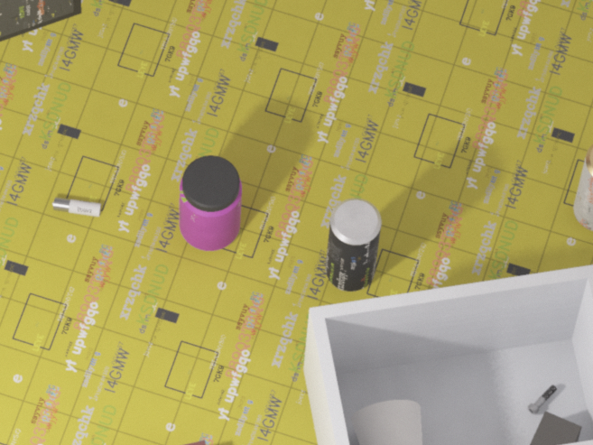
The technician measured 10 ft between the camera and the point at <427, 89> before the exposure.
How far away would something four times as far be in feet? 40 ft
